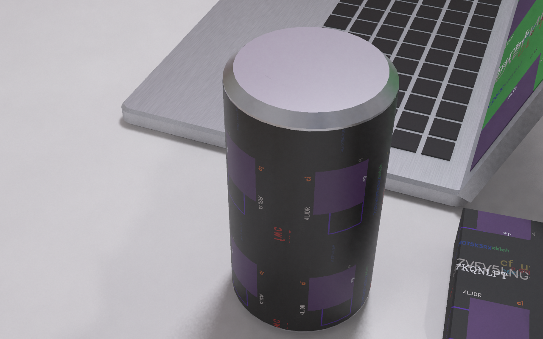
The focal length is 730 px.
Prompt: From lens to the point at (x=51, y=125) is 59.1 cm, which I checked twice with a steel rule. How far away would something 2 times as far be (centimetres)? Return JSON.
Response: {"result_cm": 118.2}

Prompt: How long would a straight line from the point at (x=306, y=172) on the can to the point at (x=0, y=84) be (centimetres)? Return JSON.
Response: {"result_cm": 39.1}

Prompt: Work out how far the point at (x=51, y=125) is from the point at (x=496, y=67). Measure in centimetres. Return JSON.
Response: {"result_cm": 37.8}

